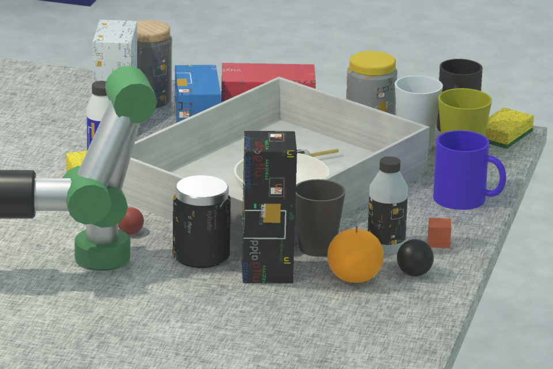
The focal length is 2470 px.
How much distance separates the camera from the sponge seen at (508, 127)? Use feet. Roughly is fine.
13 ft.
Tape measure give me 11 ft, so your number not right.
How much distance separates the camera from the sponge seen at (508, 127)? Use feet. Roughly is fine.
11 ft.
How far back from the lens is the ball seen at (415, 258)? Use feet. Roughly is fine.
10 ft.
